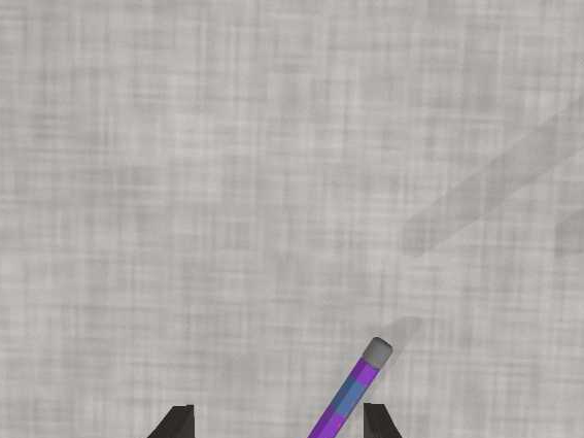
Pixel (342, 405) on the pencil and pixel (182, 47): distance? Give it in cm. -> 15.4
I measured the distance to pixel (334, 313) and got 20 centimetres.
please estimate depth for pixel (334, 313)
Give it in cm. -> 20
